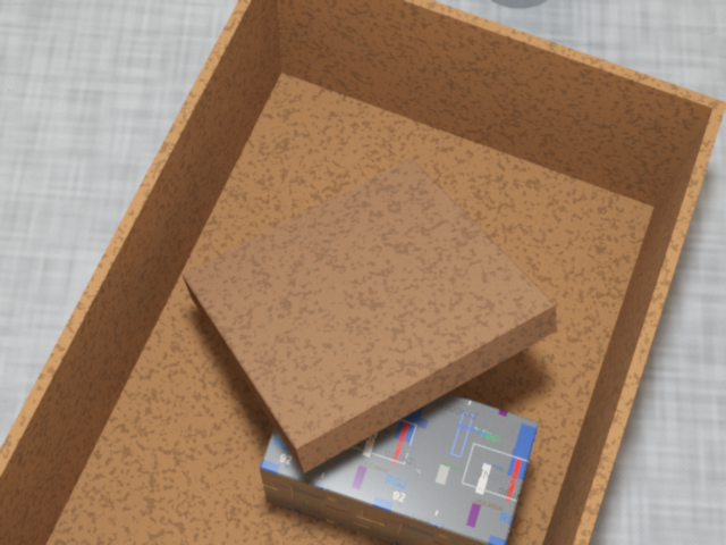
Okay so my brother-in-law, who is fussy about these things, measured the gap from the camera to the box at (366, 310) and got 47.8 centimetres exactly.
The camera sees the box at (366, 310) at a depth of 47.8 centimetres.
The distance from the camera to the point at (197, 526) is 52.9 centimetres.
